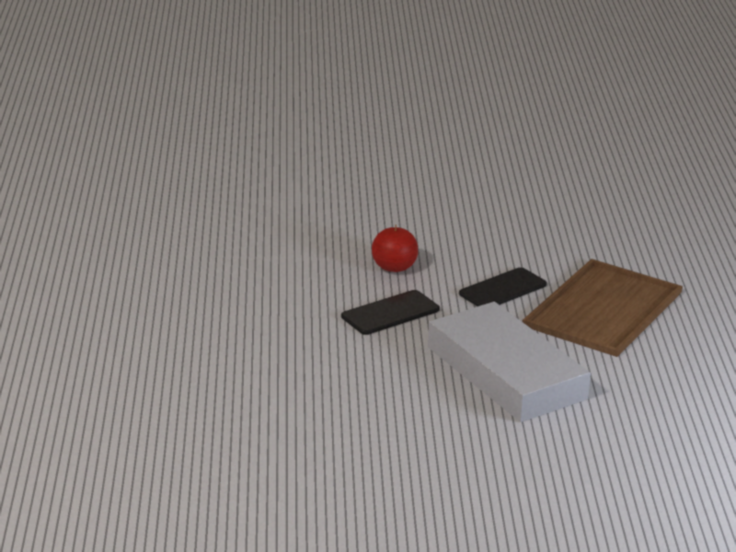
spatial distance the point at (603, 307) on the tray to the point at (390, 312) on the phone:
34 cm.
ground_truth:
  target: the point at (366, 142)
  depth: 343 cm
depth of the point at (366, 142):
343 cm.
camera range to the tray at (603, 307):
289 cm.
